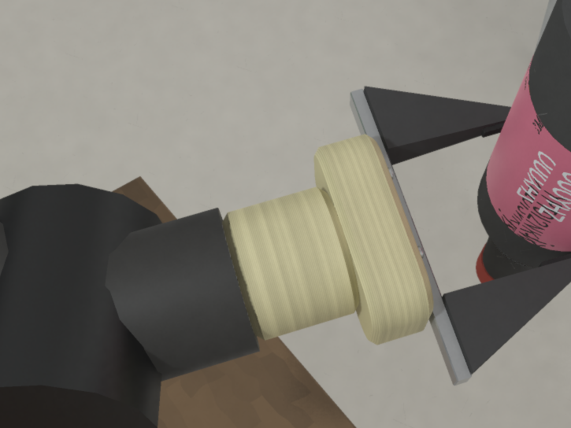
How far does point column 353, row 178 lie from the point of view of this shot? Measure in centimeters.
29.7
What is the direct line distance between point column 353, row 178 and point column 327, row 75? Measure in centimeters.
180.7
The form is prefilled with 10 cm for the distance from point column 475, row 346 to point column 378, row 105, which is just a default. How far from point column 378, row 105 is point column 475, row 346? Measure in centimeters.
10.7
